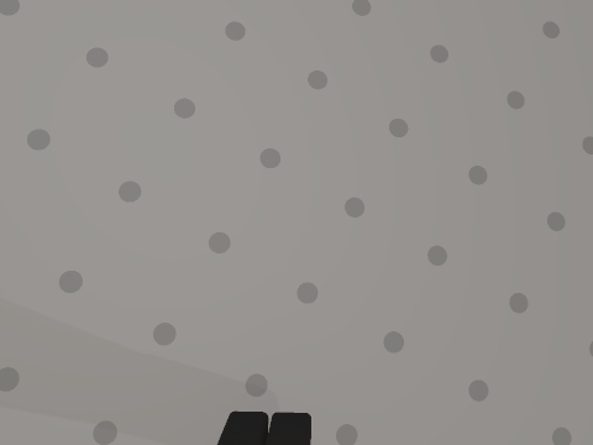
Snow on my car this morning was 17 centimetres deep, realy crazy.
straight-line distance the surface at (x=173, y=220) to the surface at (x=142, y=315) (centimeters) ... 2
